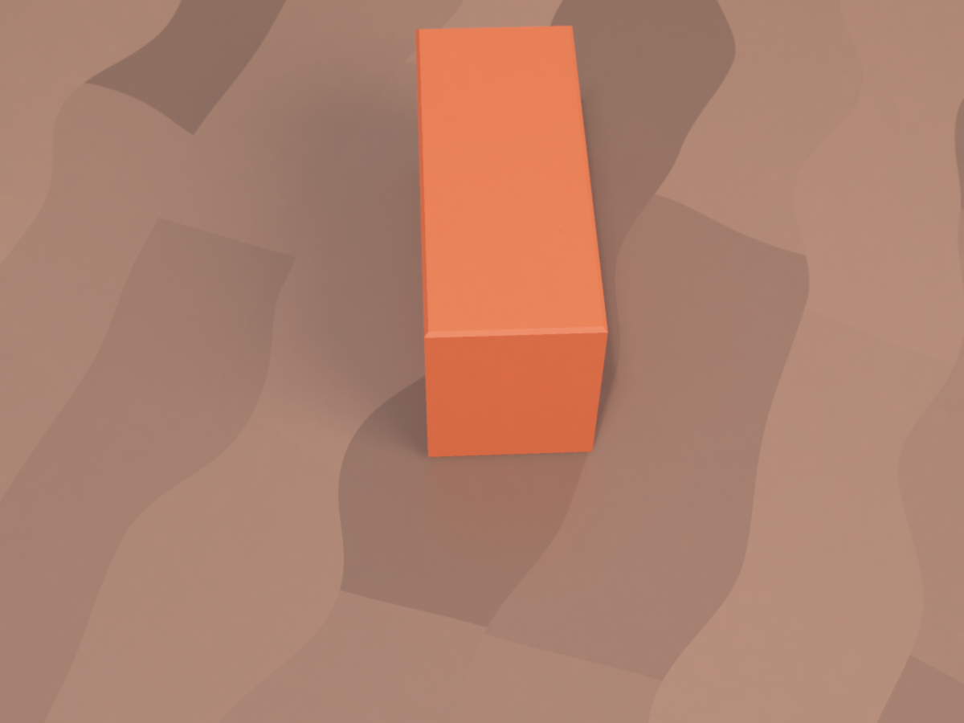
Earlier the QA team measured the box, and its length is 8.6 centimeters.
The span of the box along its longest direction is 8.6 centimeters.
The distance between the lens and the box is 27.2 centimeters.
